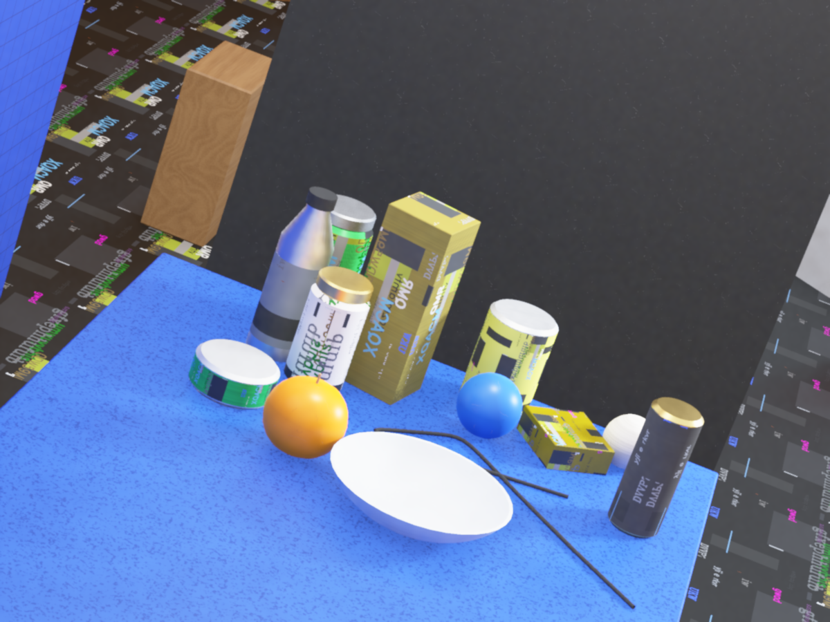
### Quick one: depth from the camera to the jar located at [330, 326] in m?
About 2.43 metres

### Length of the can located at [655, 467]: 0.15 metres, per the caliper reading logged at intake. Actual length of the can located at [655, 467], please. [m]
0.15 metres

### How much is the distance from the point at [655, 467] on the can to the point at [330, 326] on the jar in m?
About 0.37 metres

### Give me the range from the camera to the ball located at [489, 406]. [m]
About 2.62 metres

